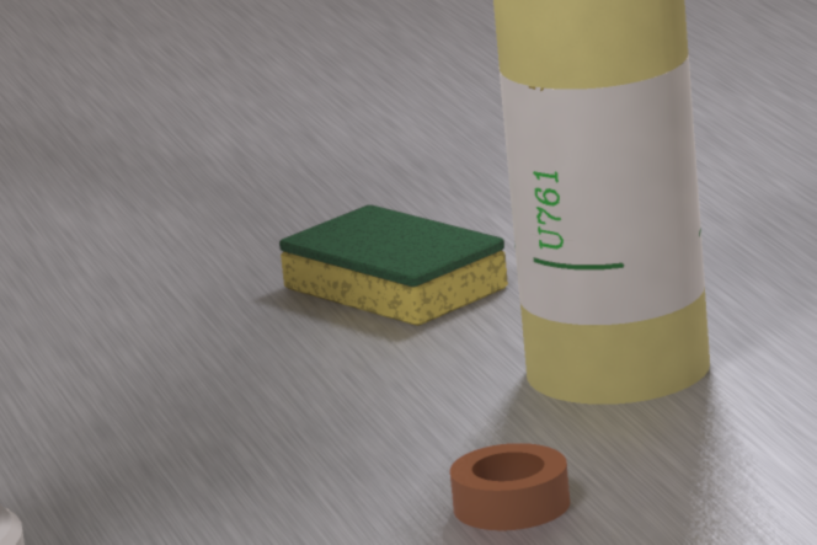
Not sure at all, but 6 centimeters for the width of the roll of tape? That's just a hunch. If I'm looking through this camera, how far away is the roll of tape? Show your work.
Real size ≈ 5.1 cm
Edges: (451, 491), (568, 482)
Size in pixels = √((568 − 451)² + (491 − 482)²) = 117 px
Focal length ≈ 3580 px
Depth = focal length × real size / size in pixels = 3580 × 5.1 / 117 = 156.1 cm
